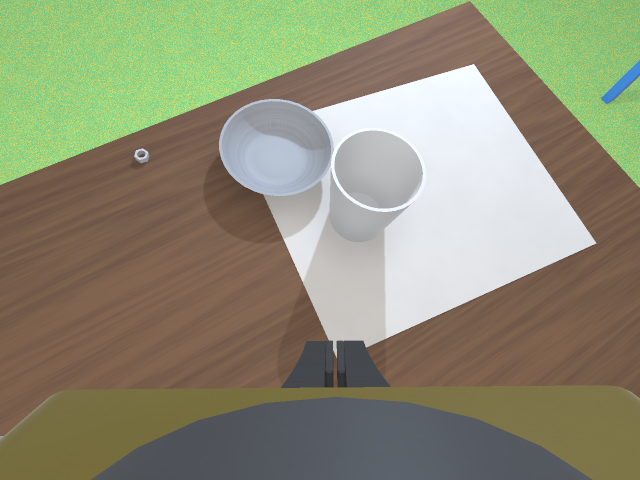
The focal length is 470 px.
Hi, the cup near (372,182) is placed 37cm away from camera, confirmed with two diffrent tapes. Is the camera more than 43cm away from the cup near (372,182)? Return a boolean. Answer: false
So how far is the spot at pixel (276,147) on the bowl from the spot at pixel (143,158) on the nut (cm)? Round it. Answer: 11cm
